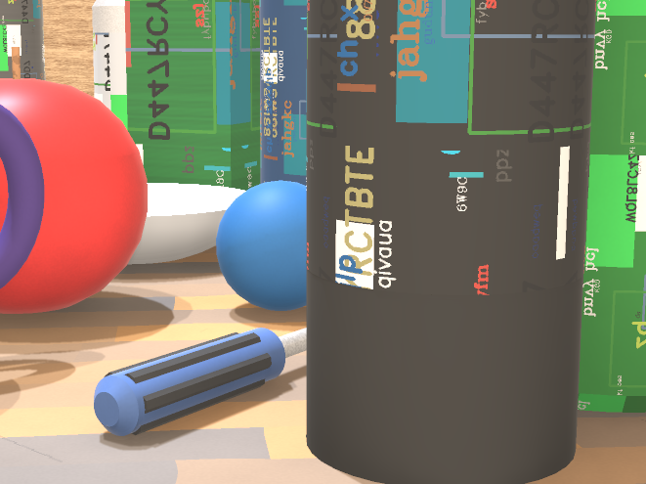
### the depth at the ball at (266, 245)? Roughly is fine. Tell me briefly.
It's roughly 37 cm from the lens.

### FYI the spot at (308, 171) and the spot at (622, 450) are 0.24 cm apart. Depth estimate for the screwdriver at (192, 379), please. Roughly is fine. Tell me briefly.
Estimated at 28 cm.

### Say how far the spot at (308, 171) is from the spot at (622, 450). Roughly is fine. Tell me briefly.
It looks closer to 9 cm, so I'd double-check that 0.24 cm.

